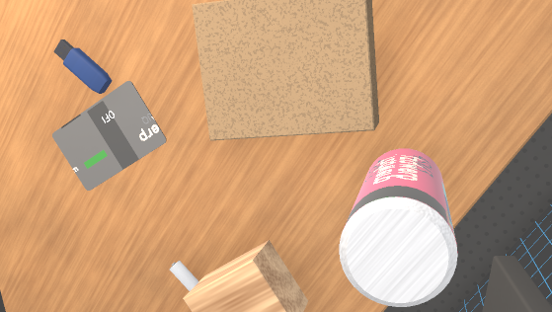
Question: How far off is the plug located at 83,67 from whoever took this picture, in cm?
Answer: 38.3 centimeters.

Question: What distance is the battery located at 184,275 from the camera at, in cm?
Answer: 39.5 centimeters.

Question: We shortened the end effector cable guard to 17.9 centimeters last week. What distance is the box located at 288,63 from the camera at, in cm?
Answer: 30.6 centimeters.

